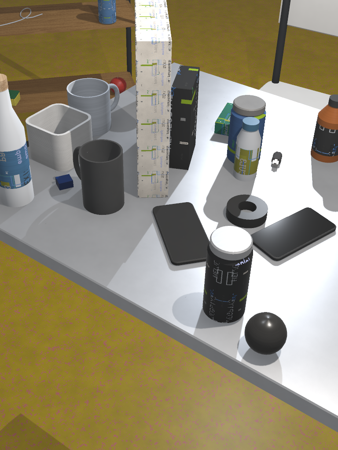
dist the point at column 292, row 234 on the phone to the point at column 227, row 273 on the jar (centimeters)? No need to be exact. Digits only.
25
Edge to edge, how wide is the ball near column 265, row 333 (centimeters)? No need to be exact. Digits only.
5
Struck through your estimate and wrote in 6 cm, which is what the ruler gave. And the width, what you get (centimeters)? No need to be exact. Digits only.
6
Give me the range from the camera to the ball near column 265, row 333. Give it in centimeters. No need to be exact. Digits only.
87
